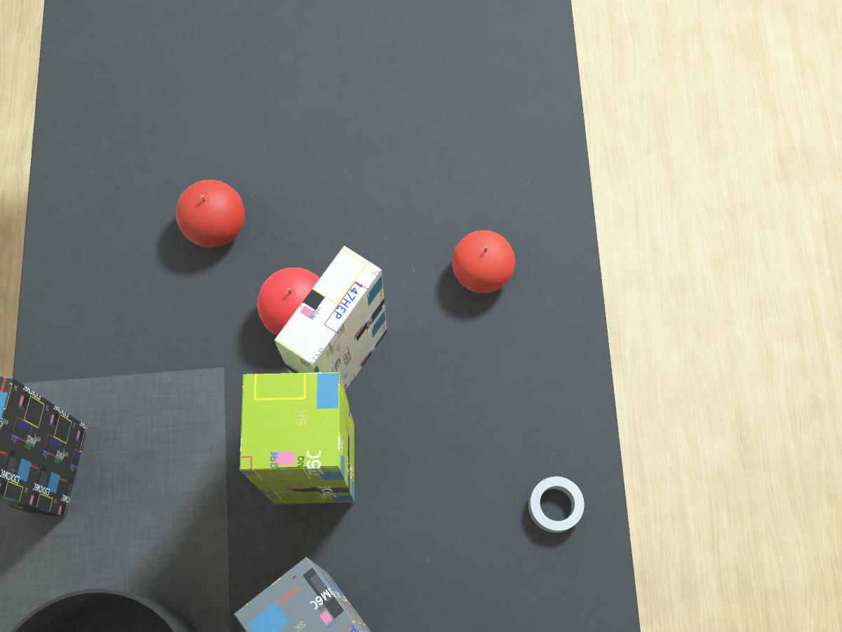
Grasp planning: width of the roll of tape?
2 inches
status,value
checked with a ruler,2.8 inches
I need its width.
2.8 inches
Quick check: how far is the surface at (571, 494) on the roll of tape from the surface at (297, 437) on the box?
16 inches
